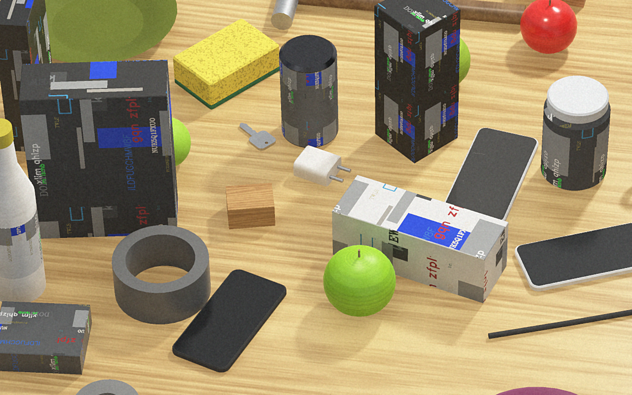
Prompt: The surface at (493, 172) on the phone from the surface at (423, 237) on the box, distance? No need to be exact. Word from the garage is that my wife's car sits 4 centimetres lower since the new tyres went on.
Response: 20 centimetres

